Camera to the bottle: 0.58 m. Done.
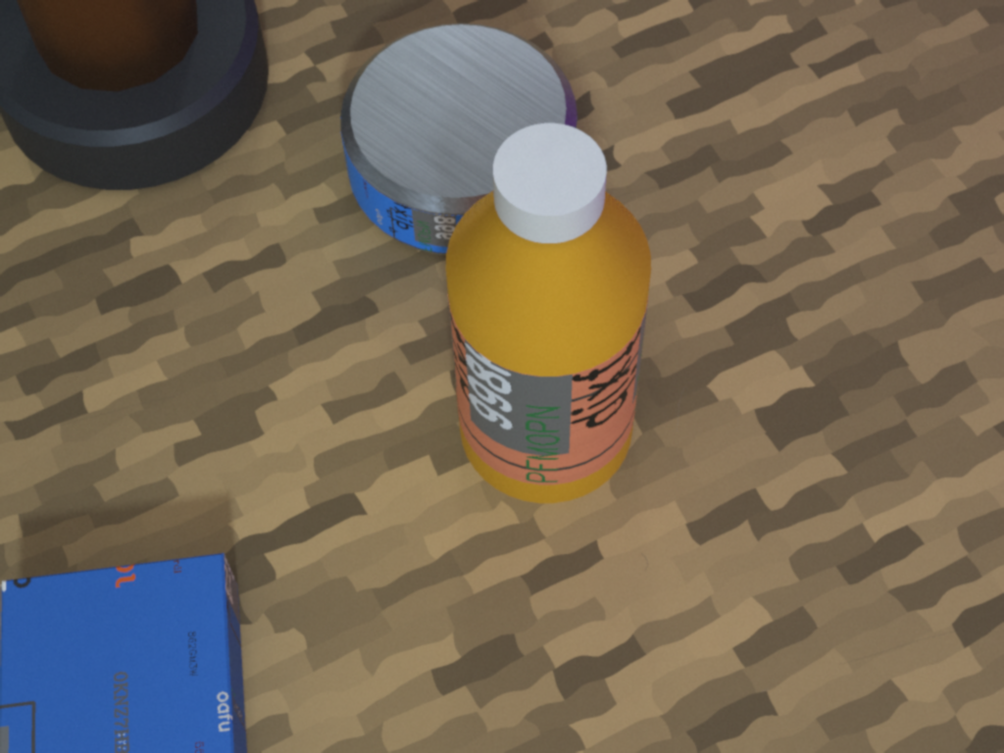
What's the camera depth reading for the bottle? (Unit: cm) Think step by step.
Depth ≈ 58.0 cm (your figure)
Answer: 58.0 cm
